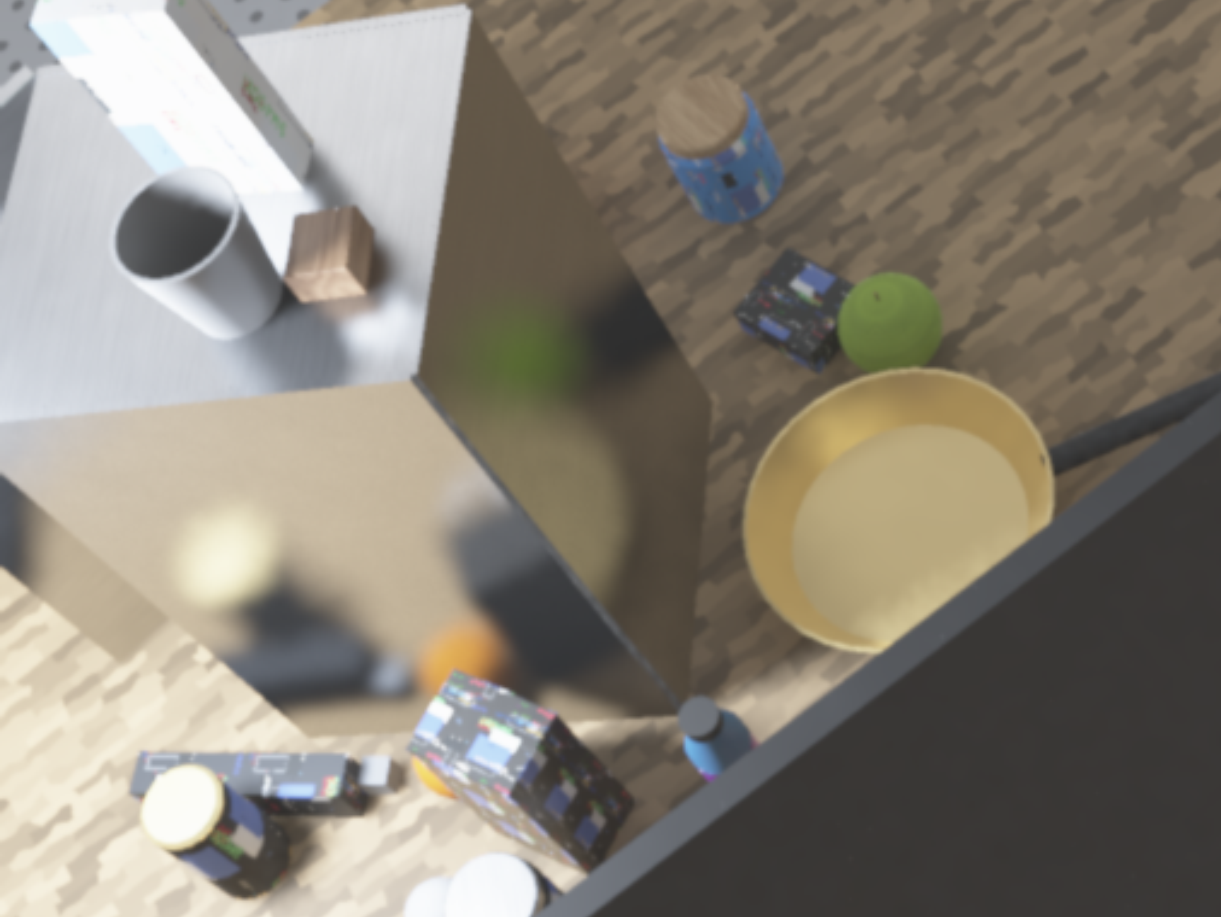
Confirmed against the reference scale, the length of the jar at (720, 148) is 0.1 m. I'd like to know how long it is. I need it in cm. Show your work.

Physical size: about 10.0 cm (from the question)
So the length is 10.0 cm.
